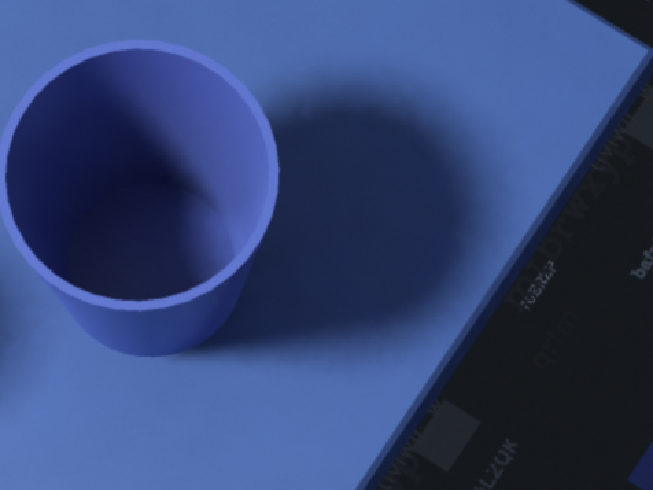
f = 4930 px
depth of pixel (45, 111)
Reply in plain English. Looks like 1.54 metres.
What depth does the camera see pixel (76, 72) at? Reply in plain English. It's roughly 1.53 metres from the lens.
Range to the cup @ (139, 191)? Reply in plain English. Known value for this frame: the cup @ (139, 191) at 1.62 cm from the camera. I think there's been a mix-up: it looks like 1.62 metres, not 1.62 cm.
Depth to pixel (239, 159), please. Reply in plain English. It's about 1.56 metres away.
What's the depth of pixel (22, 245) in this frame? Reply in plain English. Roughly 1.51 metres from the viewpoint.
